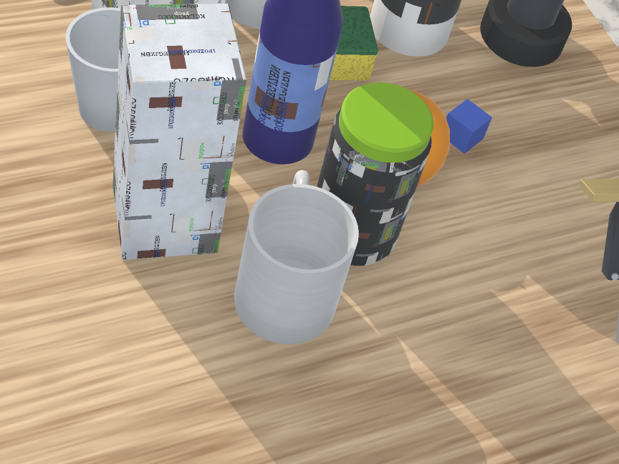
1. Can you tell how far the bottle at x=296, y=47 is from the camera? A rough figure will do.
Measured from the camera, the bottle at x=296, y=47 is 84 centimeters away.
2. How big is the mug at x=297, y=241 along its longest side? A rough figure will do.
The span of the mug at x=297, y=241 along its longest direction is 12 centimeters.
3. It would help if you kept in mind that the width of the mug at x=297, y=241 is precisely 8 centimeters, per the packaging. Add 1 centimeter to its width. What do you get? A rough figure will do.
It works out to 9 centimeters.
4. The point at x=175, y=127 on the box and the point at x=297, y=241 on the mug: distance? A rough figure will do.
Taking depth into account, the point at x=175, y=127 on the box and the point at x=297, y=241 on the mug are 17 centimeters apart.
